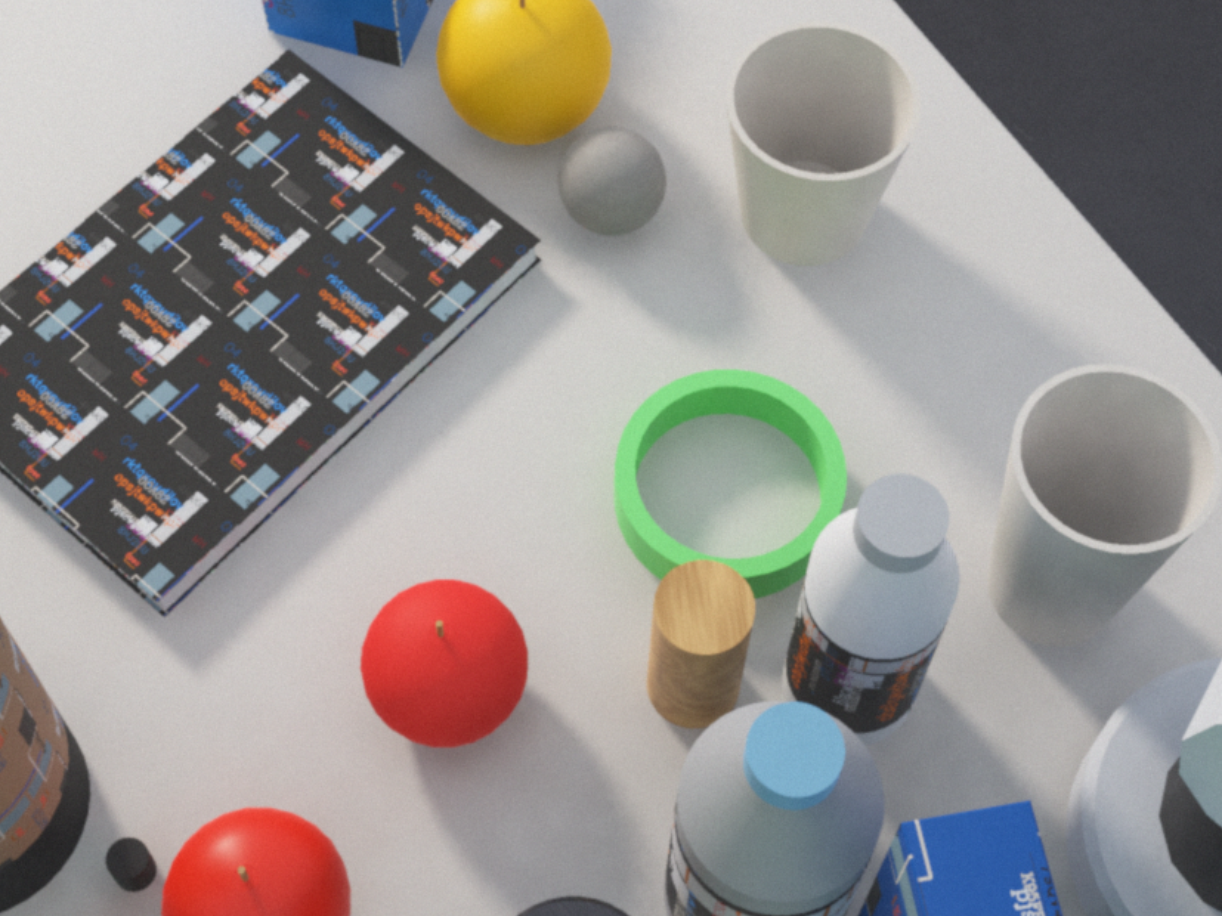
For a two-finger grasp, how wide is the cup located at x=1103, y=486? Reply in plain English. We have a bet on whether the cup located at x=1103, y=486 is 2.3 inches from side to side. Something like 2.8 inches.
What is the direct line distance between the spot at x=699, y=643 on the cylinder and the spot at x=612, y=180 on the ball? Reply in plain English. Around 8.8 inches, point to point.
